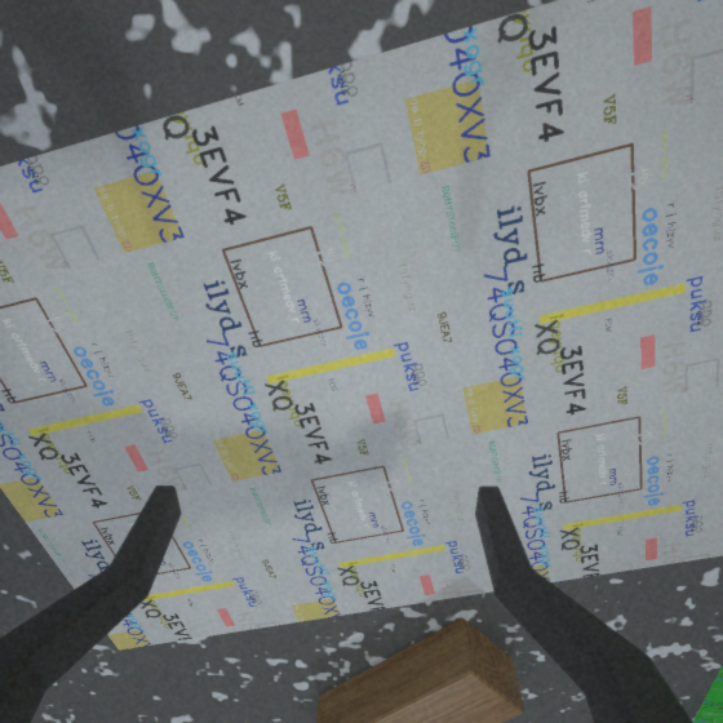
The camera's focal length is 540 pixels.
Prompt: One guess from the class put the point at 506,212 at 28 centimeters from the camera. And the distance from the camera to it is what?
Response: 16 centimeters

